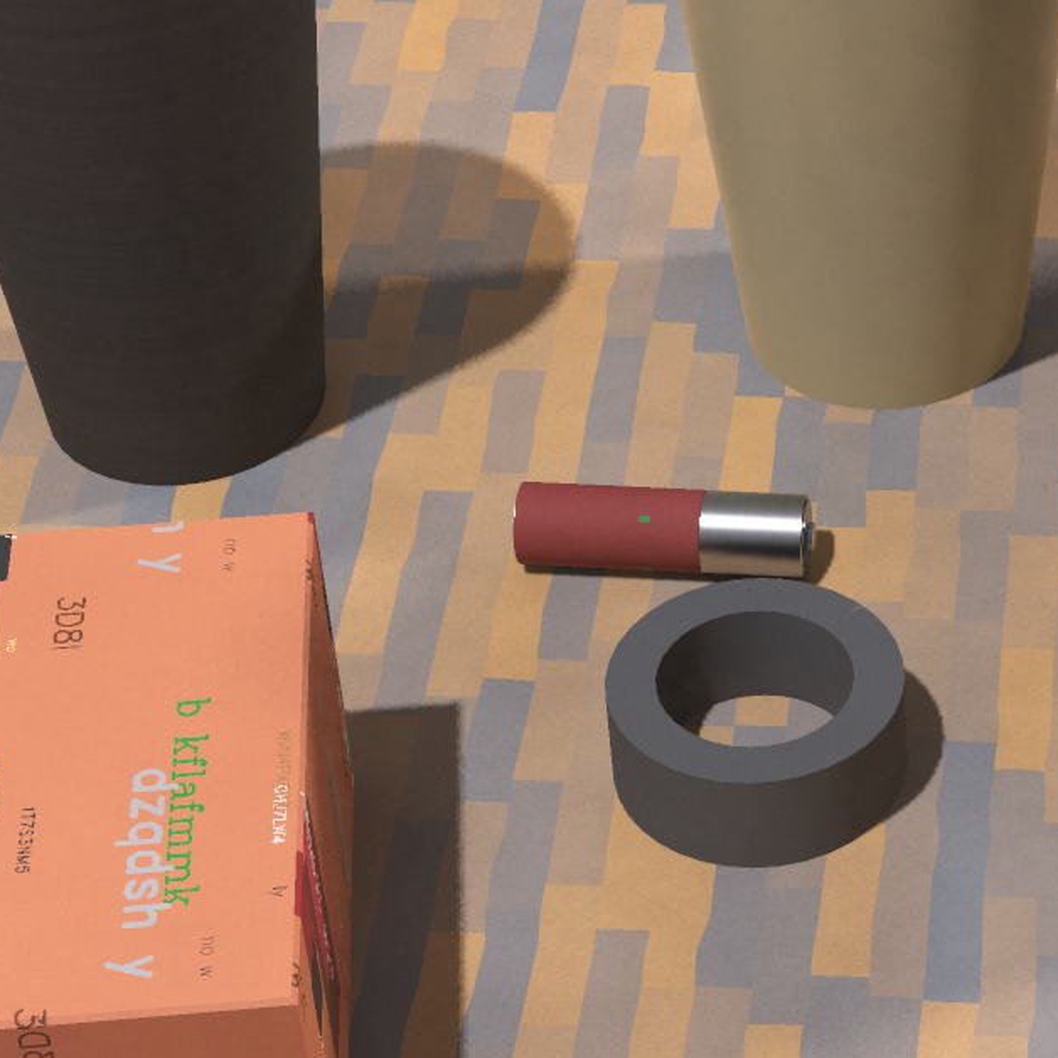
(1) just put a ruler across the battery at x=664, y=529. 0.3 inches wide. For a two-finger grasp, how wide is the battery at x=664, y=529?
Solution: 0.3 inches
